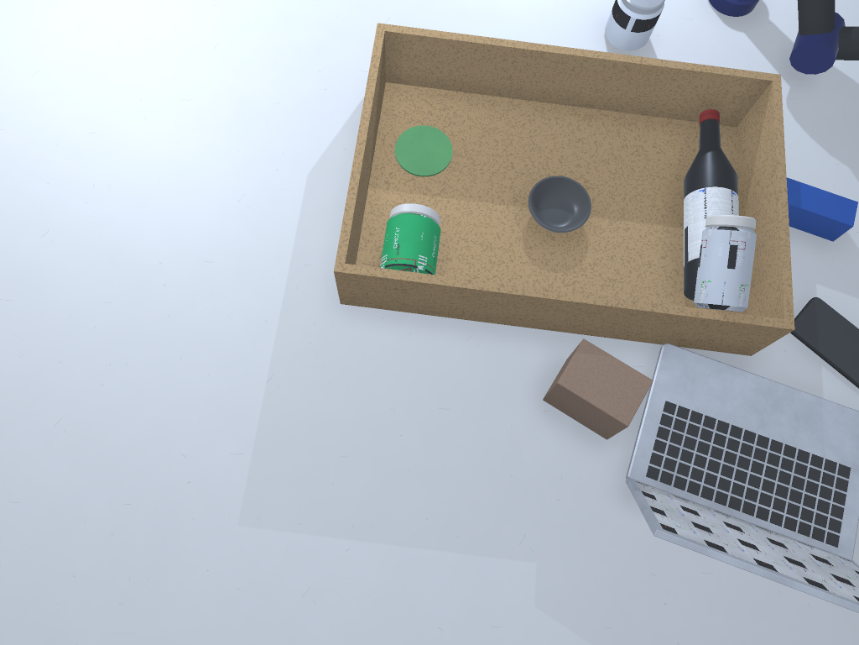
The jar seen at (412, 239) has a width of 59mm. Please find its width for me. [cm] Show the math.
Real span: about 5.9 cm (as stated)
No estimate is needed, so the answer is 5.9 cm.
